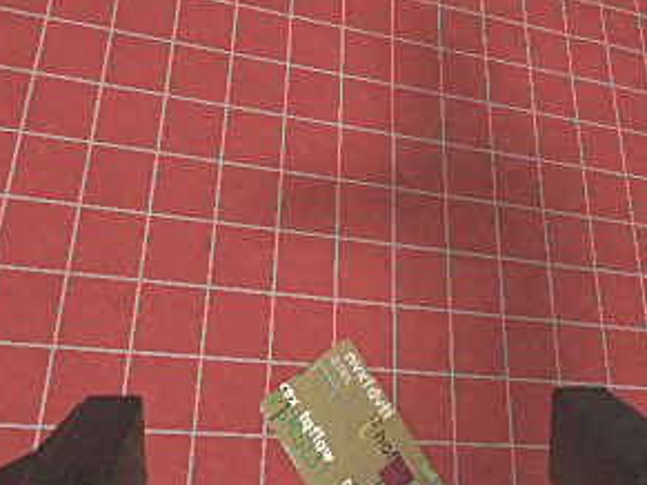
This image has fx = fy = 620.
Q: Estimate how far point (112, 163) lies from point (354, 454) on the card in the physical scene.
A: around 17.7 centimetres
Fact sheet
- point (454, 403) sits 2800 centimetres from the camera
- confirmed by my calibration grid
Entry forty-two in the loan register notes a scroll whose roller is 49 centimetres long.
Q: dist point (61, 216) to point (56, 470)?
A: around 21.8 centimetres
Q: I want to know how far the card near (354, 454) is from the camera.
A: around 29.8 centimetres
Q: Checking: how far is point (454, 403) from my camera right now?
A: 2800 centimetres can't be right. It looks like about 32.1 centimetres.
